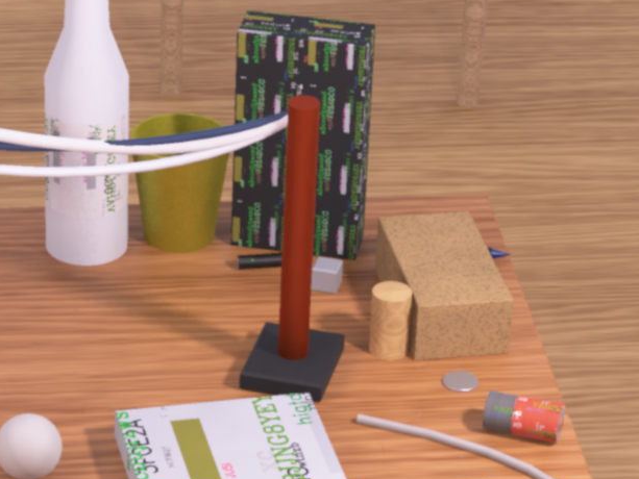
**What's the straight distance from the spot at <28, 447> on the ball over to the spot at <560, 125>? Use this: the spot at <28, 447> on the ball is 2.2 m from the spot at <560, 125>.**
2.2 m

